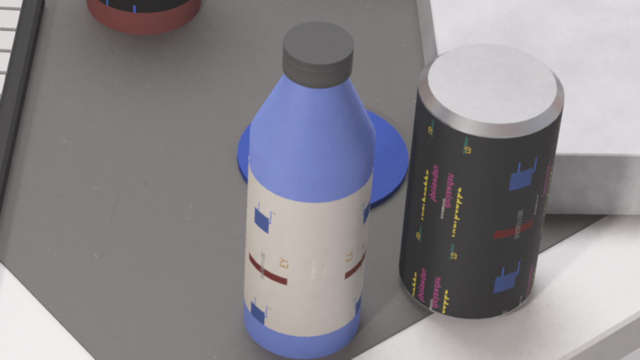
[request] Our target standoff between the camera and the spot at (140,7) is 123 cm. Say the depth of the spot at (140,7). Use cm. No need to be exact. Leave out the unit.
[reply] 109
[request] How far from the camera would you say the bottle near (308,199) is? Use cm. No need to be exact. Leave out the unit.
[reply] 85
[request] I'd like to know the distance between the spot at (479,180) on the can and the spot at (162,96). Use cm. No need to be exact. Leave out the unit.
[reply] 24
